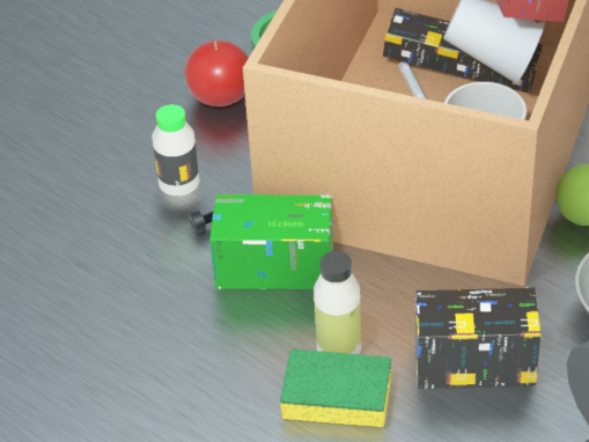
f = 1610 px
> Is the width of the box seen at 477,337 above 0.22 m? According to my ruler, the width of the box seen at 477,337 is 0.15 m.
no
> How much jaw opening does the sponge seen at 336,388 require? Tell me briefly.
0.09 m
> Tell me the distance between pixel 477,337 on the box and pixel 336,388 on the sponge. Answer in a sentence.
It comes to 0.18 m.
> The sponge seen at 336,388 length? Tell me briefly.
0.13 m.
